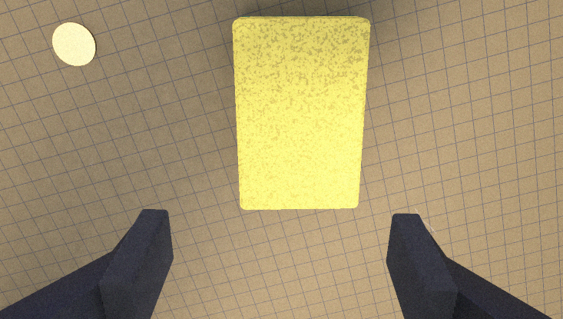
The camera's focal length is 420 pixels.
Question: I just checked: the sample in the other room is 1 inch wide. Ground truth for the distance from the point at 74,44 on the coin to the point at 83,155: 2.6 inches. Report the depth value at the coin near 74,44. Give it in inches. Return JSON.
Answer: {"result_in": 9}

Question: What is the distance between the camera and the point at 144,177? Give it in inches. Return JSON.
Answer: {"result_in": 10.2}

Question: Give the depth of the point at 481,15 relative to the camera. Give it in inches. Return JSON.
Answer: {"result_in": 9}

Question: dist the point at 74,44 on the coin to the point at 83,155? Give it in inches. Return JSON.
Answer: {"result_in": 2.6}

